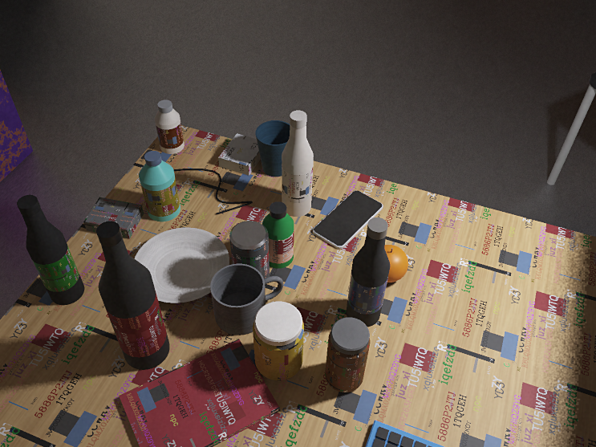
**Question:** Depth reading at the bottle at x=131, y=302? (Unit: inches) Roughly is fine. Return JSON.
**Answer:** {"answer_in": 33}

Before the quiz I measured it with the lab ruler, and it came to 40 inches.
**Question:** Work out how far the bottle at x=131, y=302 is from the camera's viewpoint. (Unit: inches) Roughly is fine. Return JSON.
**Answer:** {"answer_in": 40}

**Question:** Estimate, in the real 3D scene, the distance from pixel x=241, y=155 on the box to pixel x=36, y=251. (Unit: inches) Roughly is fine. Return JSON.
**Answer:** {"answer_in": 23}

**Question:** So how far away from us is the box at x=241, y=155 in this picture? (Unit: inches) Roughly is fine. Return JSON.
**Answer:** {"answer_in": 61}

